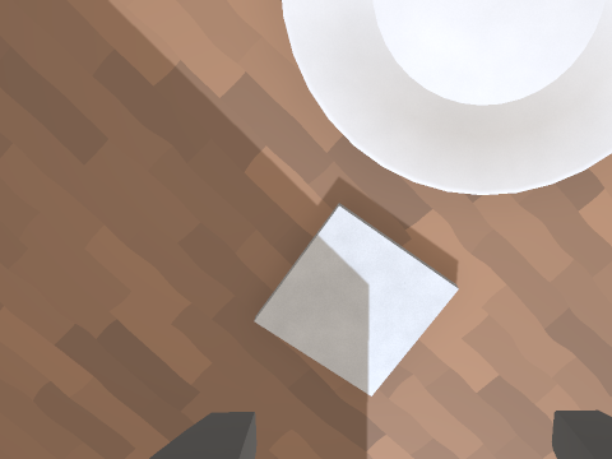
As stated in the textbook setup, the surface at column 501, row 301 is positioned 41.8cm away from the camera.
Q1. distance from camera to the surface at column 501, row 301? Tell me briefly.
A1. That's 41.8cm.

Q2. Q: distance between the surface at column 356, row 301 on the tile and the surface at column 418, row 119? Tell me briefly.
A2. 12.3cm

